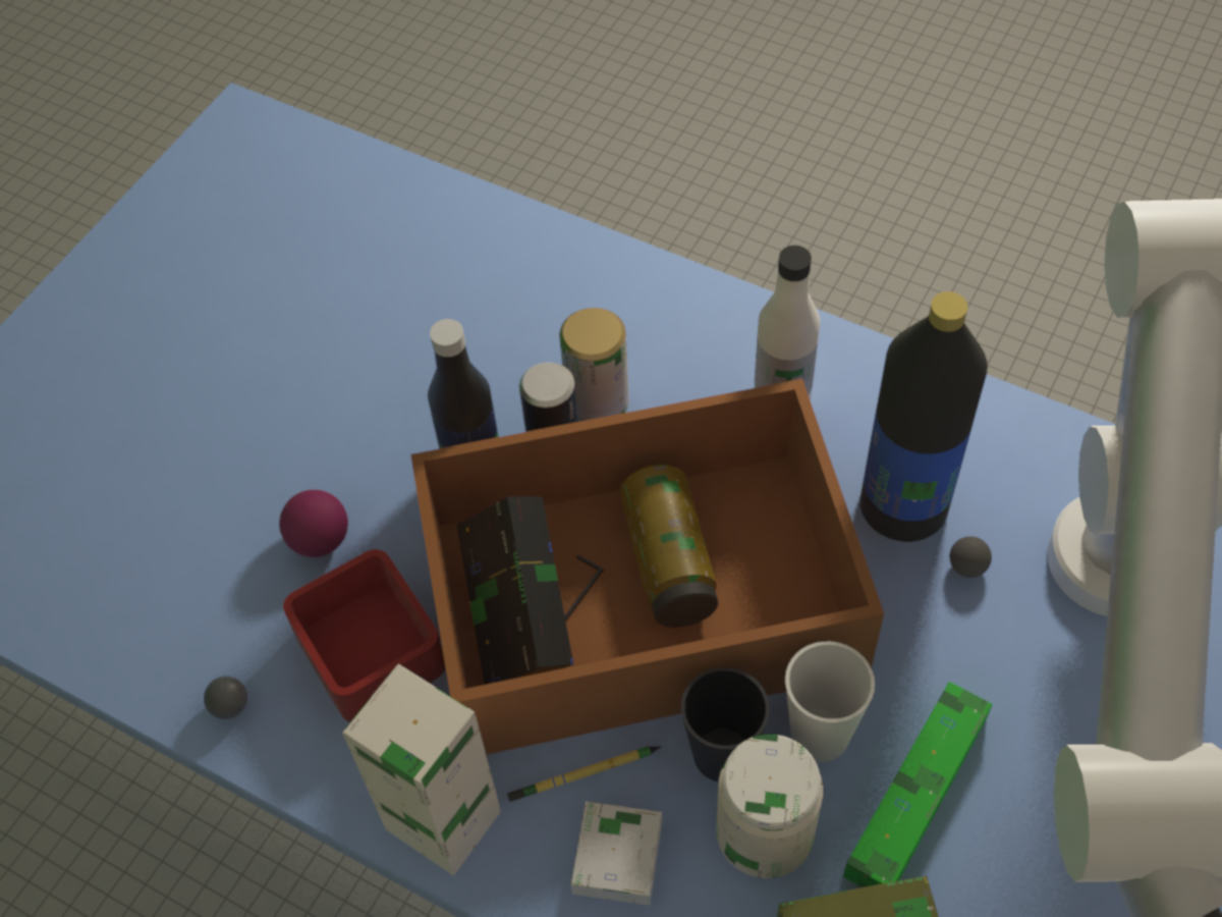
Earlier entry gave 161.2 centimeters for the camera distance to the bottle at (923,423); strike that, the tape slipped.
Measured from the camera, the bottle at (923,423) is 134.8 centimeters away.
